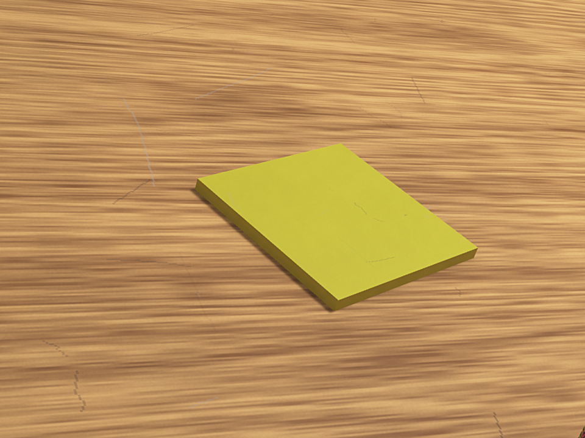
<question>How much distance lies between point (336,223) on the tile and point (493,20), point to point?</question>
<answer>24.5 cm</answer>
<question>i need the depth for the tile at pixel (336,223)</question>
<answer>38.9 cm</answer>
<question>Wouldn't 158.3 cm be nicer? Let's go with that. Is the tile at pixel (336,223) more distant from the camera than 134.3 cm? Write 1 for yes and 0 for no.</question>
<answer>0</answer>
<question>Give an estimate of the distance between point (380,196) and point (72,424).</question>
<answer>15.9 cm</answer>
